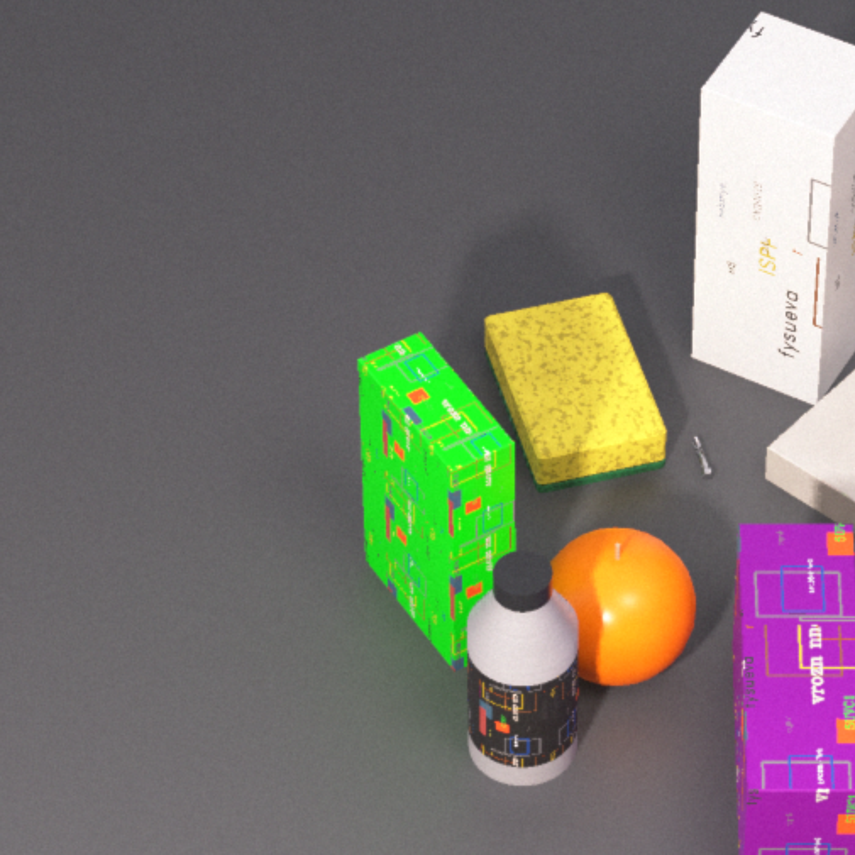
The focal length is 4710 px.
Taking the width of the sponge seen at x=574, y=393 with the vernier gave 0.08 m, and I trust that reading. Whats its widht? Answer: 0.08 m.
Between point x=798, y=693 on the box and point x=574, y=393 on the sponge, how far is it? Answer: 0.31 m.
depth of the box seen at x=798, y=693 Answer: 2.41 m.
